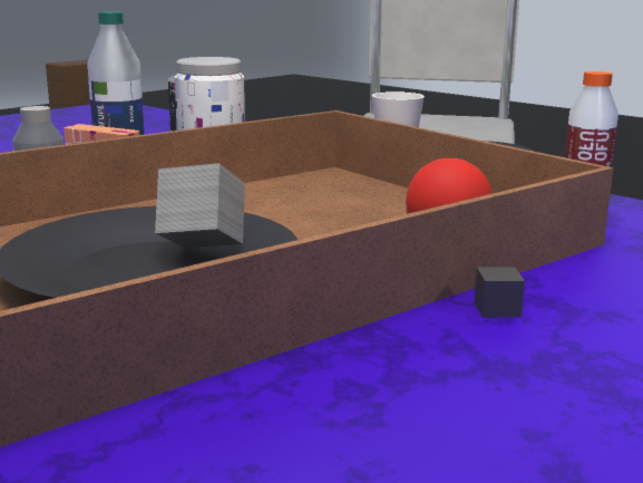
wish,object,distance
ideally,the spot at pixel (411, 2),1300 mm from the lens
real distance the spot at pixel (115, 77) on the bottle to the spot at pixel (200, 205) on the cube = 372 mm
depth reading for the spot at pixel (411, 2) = 2380 mm
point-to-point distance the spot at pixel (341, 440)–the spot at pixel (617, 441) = 154 mm
